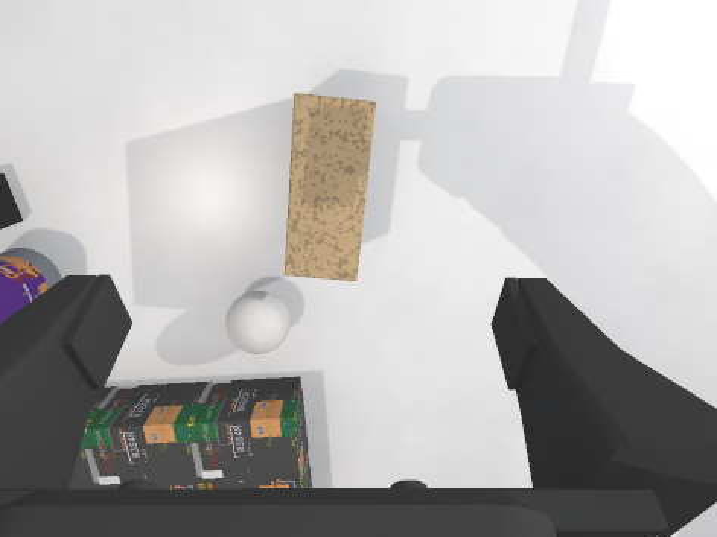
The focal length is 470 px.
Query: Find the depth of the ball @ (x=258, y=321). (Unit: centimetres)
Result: 28
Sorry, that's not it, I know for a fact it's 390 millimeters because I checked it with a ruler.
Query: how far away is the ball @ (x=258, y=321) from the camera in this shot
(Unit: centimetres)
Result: 39
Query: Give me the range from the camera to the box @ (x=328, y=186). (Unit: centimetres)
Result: 32.1
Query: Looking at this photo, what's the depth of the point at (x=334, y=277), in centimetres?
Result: 34.4
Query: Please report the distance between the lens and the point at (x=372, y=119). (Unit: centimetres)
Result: 30.7
